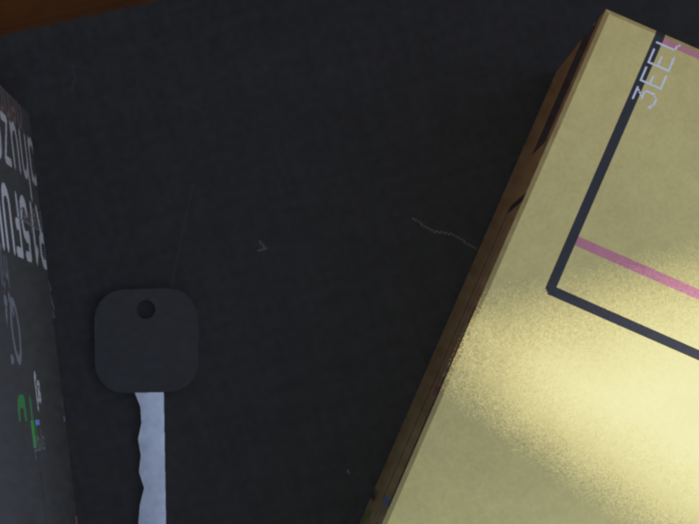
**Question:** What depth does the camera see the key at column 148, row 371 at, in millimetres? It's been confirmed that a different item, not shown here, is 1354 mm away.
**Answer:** 385

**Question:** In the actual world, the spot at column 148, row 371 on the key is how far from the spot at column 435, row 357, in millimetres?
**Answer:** 61

